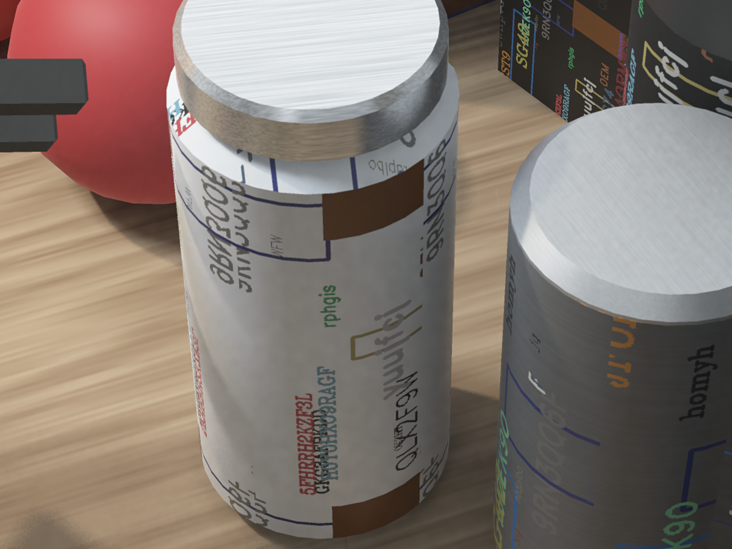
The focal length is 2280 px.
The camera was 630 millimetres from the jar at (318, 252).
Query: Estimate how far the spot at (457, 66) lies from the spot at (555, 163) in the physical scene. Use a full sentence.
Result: In the real scene, the spot at (555, 163) and the spot at (457, 66) are separated by 267 millimetres, point to point.
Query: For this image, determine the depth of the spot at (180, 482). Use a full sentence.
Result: The spot at (180, 482) has a depth from the camera of 752 millimetres.
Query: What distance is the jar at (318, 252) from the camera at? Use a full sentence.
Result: The camera sees the jar at (318, 252) at a depth of 630 millimetres.
